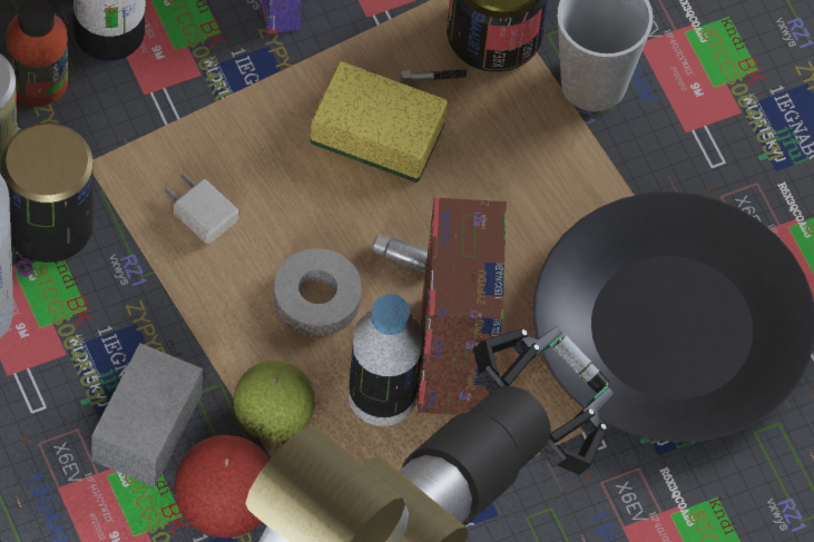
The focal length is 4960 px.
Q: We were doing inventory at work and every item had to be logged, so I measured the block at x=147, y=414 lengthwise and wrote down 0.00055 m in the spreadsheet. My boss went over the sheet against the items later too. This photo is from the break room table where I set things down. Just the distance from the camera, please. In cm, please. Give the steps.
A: 0.00055 m can't be right, so I'll go by the picture.
True size ≈ 10.2 cm
Endpoints: (118, 471), (175, 358)
Apparent size = √((175 − 118)² + (471 − 358)²) = 127 px
Distance from the camera = focal length × true size ÷ apparent size = 4960 × 10.2 ÷ 127 = 398.4 cm
